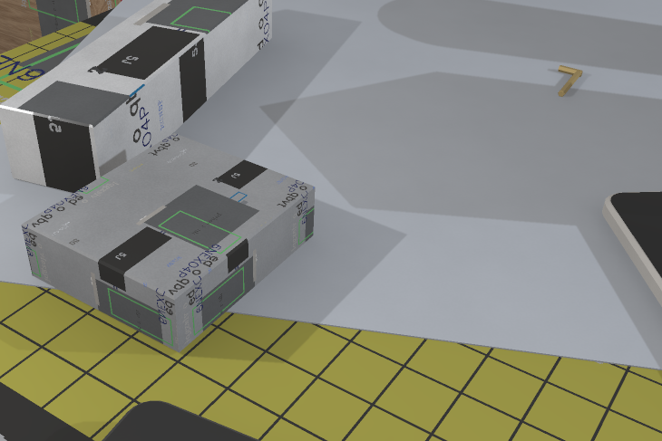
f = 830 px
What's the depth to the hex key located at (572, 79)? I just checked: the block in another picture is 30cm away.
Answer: 46.5cm
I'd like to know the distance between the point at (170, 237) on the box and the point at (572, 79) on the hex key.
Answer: 27.1cm
